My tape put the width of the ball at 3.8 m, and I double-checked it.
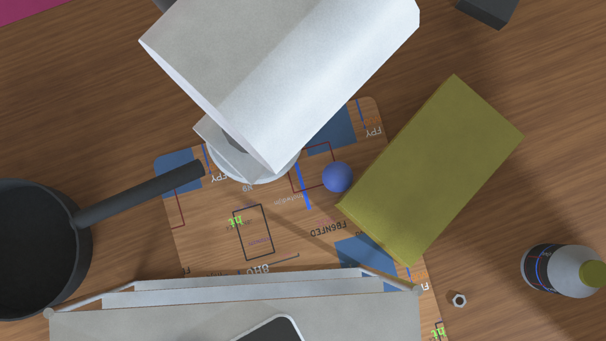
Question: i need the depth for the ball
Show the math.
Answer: 3.8 m can't be right, so I'll go by the picture.
Physical span: about 3.8 cm
Edge pixels: (322, 176), (352, 176)
Span in pixels = 352 - 322 = 30 px
Focal length: about 880 px
Depth = focal length * physical span / span in pixels = 880 * 3.8 / 30 = 111.5 cm
